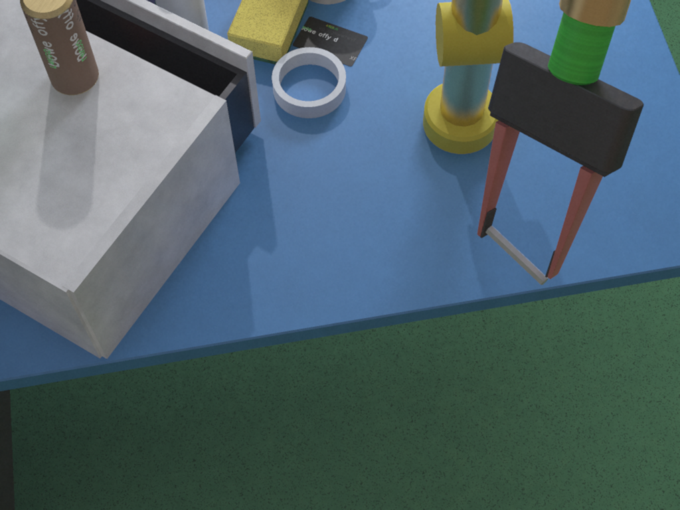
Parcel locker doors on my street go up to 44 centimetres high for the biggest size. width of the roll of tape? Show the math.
Distance from the camera ≈ 138.5 cm
Edges: (272, 82), (345, 82)
Size in the image = 345 - 272 = 73 px
Focal length ≈ 1100 px
True size = distance from the camera · size in the image / focal length = 138.5 · 73 / 1100 = 9.2 cm
